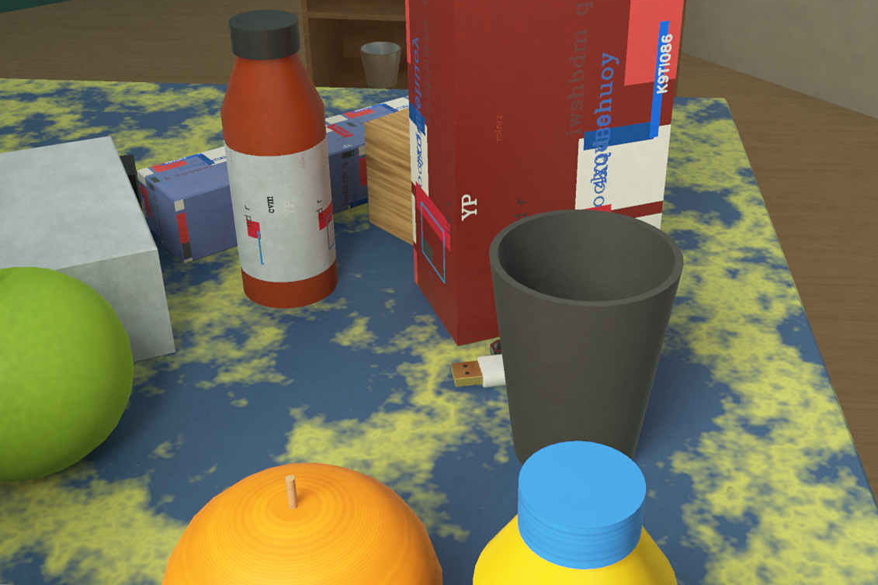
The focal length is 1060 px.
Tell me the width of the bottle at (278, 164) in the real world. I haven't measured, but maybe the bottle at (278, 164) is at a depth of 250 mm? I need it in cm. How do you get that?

Depth: about 48.5 cm
Edges: (227, 163), (327, 154)
Span in the image = sqrt((327 - 227)^2 + (163 - 154)^2) = 100 px
True span = depth * span in the image / focal length = 48.5 * 100 / 1060 = 4.6 cm
